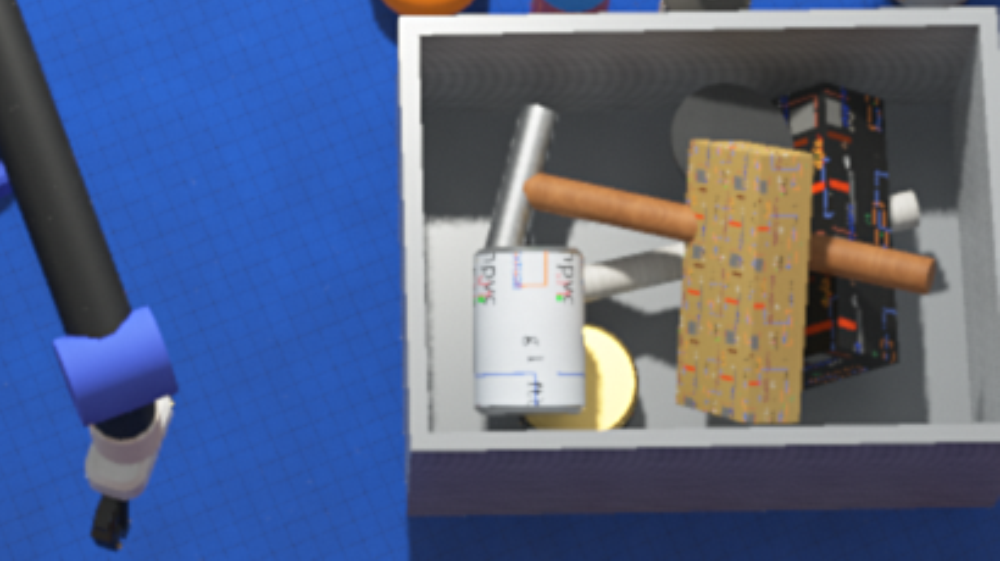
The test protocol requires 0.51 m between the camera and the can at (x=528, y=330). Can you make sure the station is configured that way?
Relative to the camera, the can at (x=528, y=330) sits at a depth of 3.4 m.
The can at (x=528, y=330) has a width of 0.07 m.
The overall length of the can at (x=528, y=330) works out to 0.11 m.
